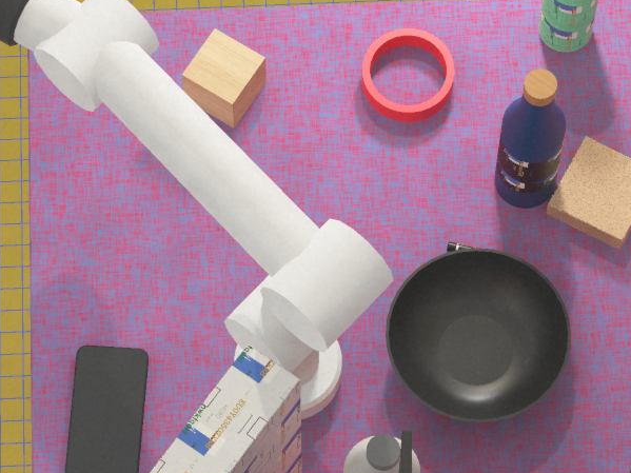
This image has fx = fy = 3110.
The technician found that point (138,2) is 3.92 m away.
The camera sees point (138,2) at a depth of 3.92 m.
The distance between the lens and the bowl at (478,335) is 3 m.
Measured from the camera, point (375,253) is 2.65 m away.
